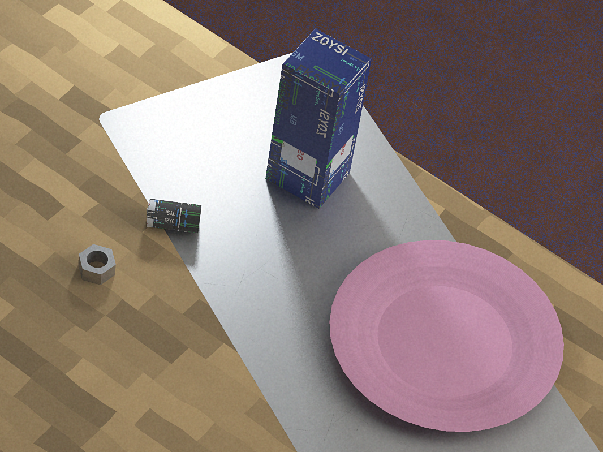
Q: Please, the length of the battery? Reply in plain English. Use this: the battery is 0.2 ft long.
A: Along its longest axis, the battery measures 0.2 ft.
